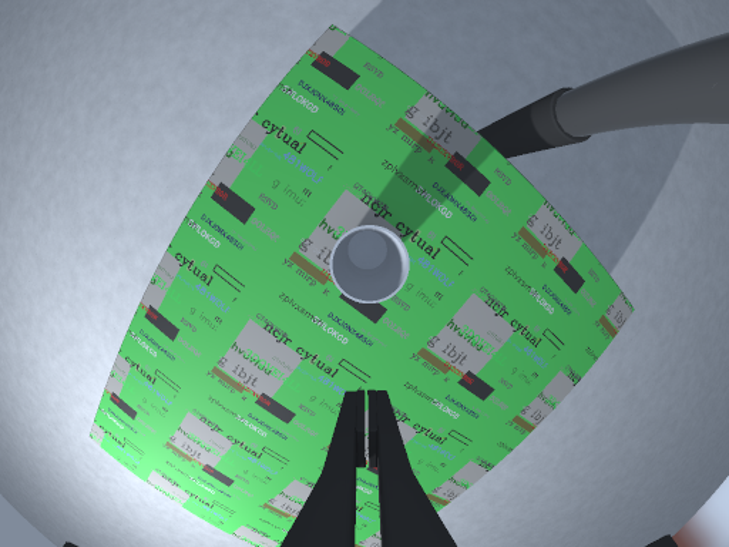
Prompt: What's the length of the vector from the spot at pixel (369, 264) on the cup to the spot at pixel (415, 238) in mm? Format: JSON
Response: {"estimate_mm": 74}

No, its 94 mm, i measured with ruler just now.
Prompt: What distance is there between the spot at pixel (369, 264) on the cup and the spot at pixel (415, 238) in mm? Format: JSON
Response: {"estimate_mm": 94}

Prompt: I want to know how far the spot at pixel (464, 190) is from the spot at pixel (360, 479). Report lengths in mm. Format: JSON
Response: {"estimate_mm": 692}

